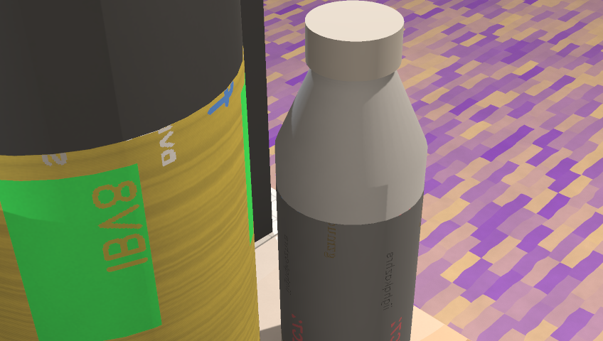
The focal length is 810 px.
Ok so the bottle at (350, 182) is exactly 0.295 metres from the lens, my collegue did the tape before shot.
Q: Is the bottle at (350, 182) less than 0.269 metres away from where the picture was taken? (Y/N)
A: N.
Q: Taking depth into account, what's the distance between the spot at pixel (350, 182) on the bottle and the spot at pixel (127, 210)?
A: 0.102 metres.
